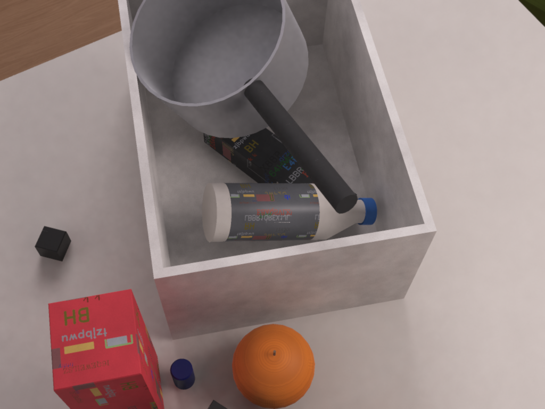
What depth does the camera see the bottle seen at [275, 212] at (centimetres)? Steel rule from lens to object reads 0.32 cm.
It looks closer to 75.2 cm, so I'd double-check that 0.32 cm.

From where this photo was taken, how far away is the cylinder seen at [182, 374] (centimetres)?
74.5 cm

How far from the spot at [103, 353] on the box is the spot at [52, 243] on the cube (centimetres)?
26.4 cm

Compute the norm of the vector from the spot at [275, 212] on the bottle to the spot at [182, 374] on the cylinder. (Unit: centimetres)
18.7 cm

